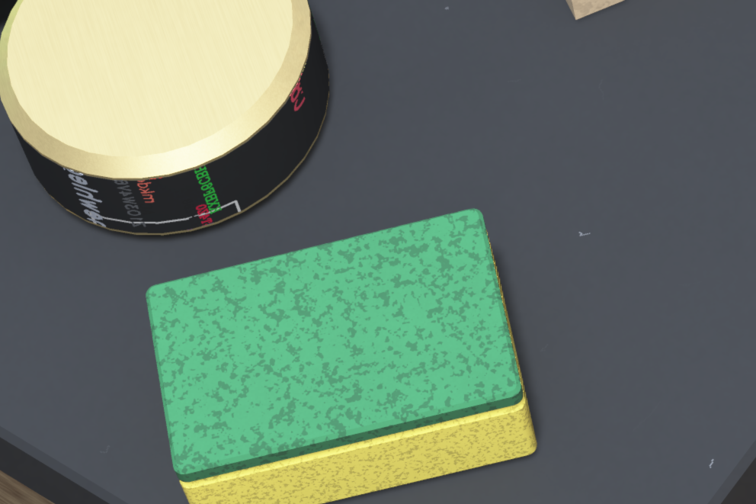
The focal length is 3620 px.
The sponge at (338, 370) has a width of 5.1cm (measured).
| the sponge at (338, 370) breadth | 5.1cm |
